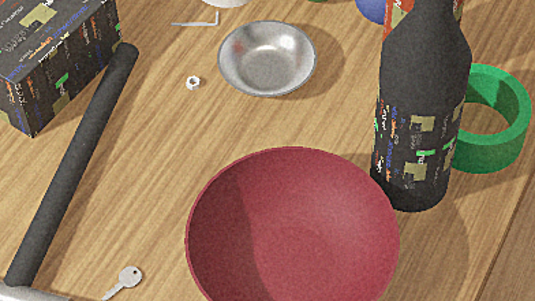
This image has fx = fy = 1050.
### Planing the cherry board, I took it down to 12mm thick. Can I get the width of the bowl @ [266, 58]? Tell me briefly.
In reality, the bowl @ [266, 58] is 103mm wide.

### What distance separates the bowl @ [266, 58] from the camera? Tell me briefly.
Measured from the camera, the bowl @ [266, 58] is 1116mm away.

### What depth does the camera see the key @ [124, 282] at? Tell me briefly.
Relative to the camera, the key @ [124, 282] sits at a depth of 941mm.

